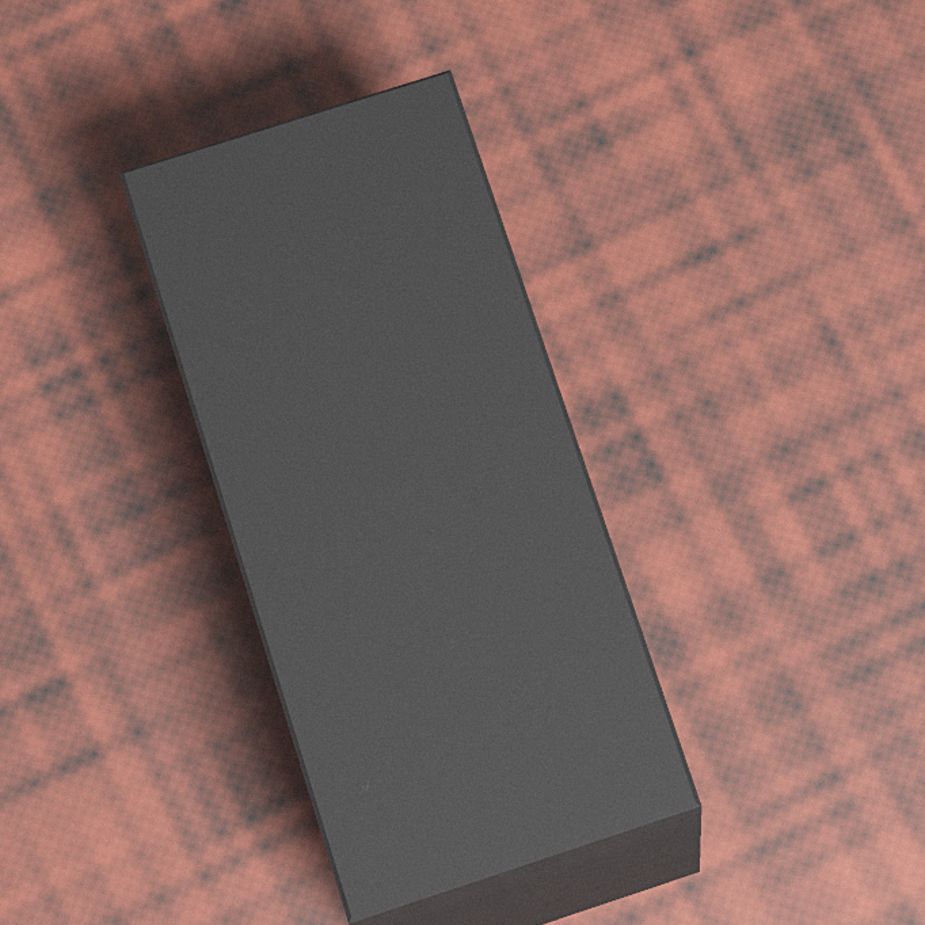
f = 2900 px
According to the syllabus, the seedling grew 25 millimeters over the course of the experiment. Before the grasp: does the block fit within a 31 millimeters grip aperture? no
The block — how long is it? 105 millimeters
